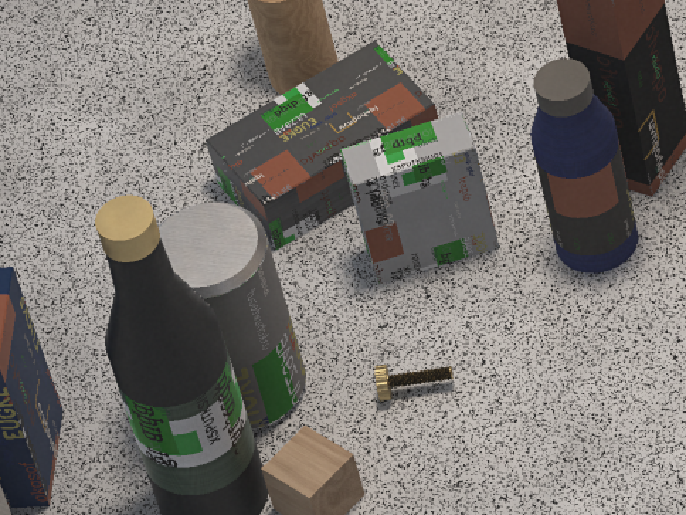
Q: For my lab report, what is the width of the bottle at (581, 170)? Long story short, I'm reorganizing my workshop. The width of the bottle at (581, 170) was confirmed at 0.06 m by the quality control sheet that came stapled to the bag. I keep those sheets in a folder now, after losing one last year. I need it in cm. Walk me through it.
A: Real size = 6.0 cm (your figure)
So the width is 6.0 cm.
